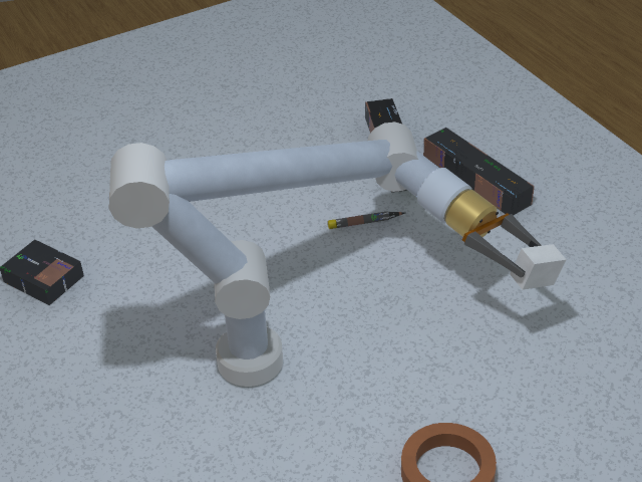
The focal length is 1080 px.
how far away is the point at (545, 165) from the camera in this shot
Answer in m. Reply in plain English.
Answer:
Along the camera's viewing axis, the point at (545, 165) is 1.71 metres out.
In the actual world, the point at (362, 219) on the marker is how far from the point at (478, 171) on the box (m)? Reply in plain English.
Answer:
The Euclidean distance from the point at (362, 219) on the marker to the point at (478, 171) on the box measures 0.2 metres.
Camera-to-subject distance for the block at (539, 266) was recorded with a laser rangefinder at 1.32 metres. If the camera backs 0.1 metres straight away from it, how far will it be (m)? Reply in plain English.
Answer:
That comes to 1.42 metres.
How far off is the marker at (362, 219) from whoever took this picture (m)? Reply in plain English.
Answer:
The scene depth at the marker at (362, 219) is 1.59 metres.
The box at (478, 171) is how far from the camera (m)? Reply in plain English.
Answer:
In camera coordinates, the box at (478, 171) has a depth of 1.62 metres.
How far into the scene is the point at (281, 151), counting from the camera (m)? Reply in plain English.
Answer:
Seen from the camera, the point at (281, 151) lies at a depth of 1.31 metres.
